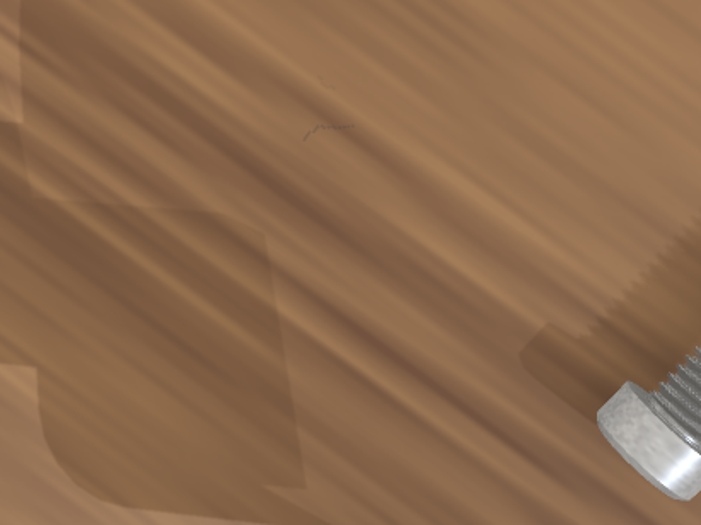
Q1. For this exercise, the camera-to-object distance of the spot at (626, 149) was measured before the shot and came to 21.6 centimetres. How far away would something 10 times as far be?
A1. 216 centimetres

